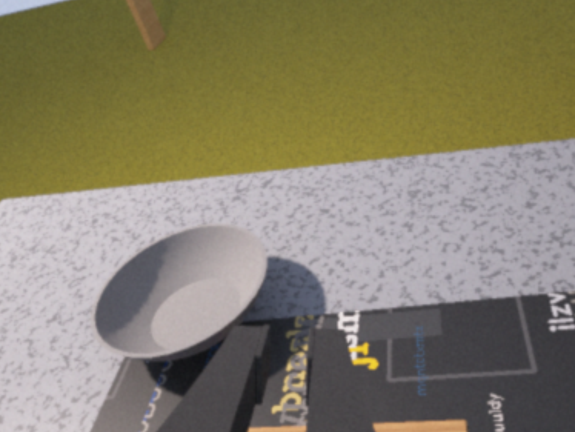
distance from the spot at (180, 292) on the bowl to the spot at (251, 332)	31.9 cm
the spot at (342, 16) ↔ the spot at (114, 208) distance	241.8 cm
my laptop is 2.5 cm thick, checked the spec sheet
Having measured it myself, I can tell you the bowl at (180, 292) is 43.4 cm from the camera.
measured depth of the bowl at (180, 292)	43.4 cm
